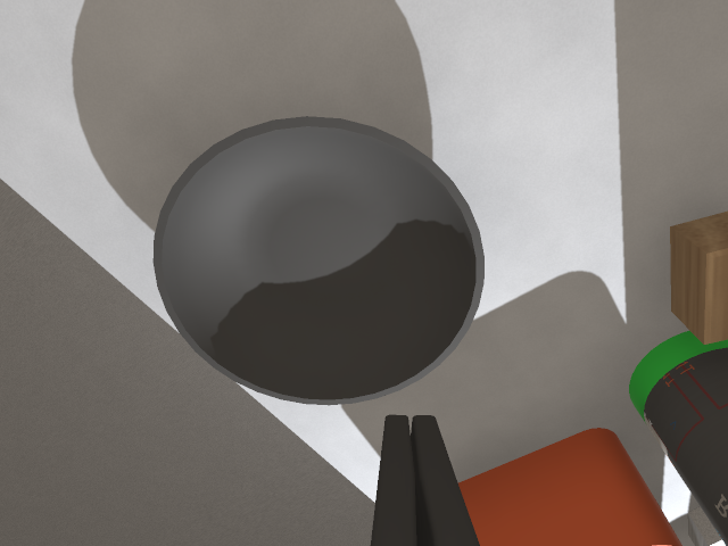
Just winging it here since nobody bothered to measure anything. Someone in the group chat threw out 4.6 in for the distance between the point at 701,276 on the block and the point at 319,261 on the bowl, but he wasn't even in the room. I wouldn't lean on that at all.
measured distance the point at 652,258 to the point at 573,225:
1.5 in
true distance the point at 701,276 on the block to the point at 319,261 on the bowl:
5.8 in
